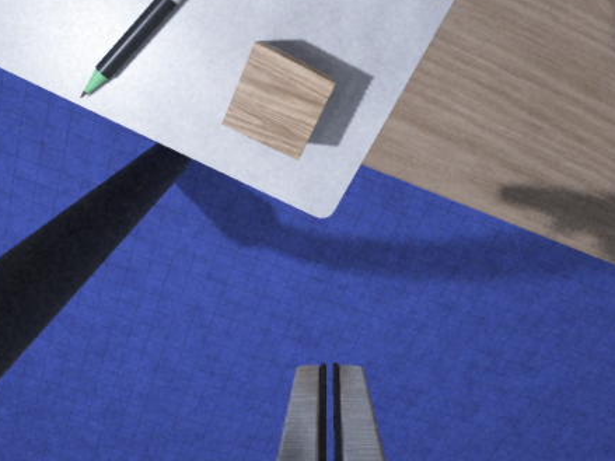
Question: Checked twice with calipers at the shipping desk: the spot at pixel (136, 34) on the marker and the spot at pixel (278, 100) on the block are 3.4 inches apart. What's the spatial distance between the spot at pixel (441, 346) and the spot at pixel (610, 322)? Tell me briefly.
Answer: 14.8 inches

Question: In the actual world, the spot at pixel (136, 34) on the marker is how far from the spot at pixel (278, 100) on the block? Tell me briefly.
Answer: Straight line: 3.4 inches.

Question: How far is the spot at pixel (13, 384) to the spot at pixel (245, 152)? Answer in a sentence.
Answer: I get 42.7 inches.

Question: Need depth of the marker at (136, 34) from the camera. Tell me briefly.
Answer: 9.2 inches.

